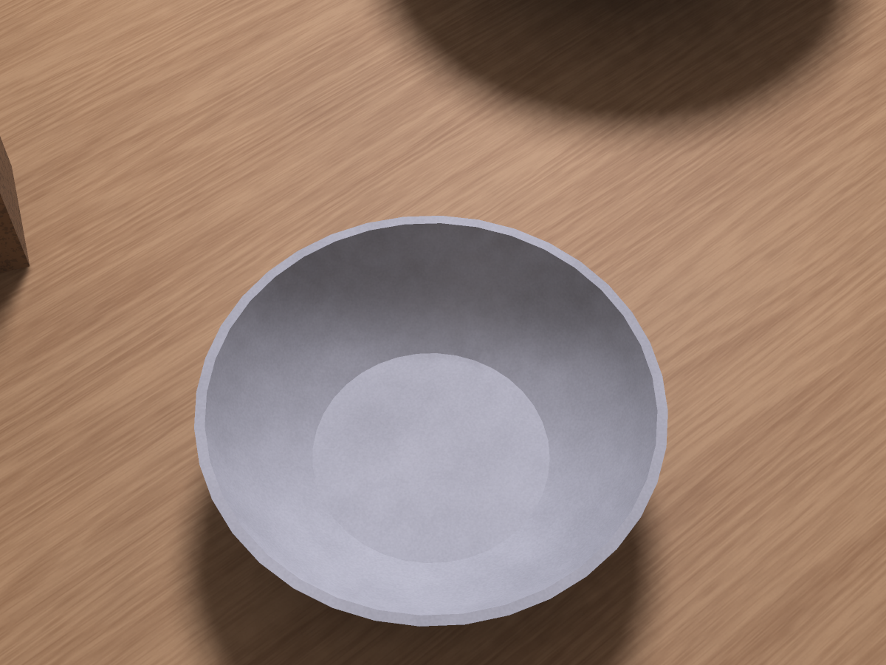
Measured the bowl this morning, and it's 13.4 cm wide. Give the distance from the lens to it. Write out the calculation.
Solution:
Physical size ≈ 13.4 cm (your figure)
Edges: (194, 421), (667, 421)
Apparent size = 667 - 194 = 473 px
Focal length ≈ 1370 px
Distance from the camera = focal length * physical size / apparent size = 1370 * 13.4 / 473 = 38.8 cm
